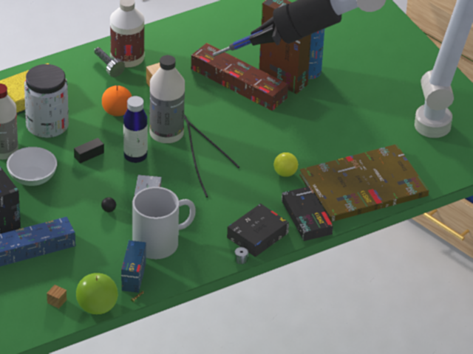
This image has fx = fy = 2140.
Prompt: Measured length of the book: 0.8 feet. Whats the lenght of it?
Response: It's 0.8 feet long.

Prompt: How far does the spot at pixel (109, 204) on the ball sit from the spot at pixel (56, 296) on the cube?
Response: 1 foot

